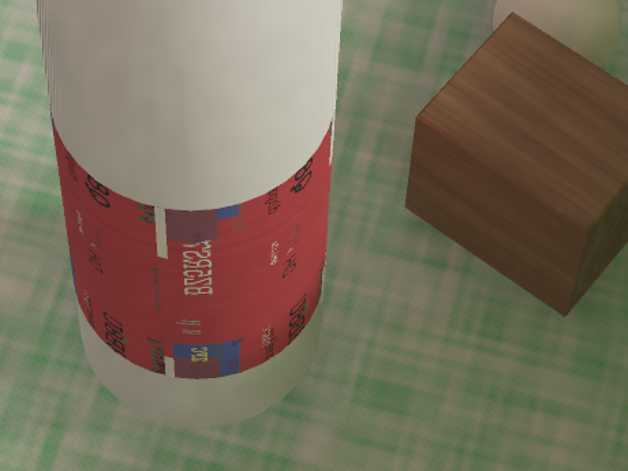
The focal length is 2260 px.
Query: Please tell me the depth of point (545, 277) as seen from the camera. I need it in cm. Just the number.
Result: 81.5
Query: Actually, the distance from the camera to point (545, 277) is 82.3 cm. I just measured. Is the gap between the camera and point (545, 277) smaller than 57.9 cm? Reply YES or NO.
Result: NO
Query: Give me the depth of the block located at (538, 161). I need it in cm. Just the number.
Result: 79.1
